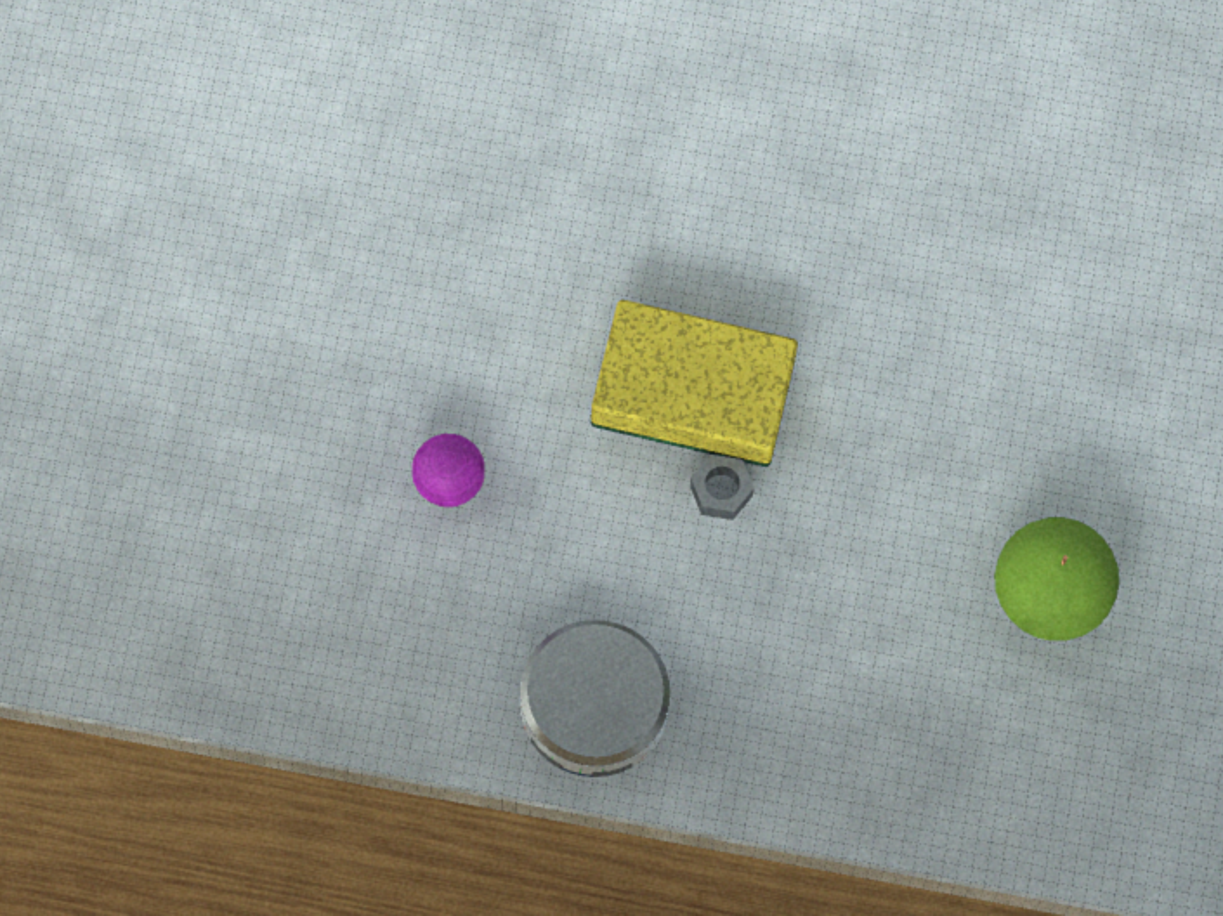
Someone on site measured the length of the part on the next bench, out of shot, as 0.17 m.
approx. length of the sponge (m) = 0.11
